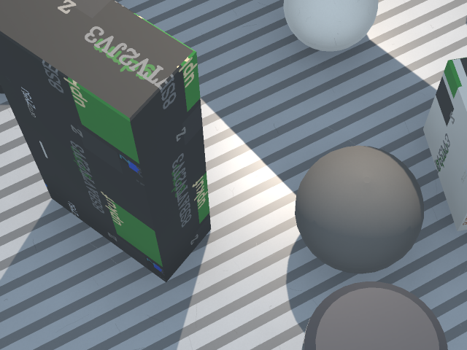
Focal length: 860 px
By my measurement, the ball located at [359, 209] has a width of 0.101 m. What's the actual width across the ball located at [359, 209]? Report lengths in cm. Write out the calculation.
Actual size: about 10.1 cm (from the question)
So the width is 10.1 cm.
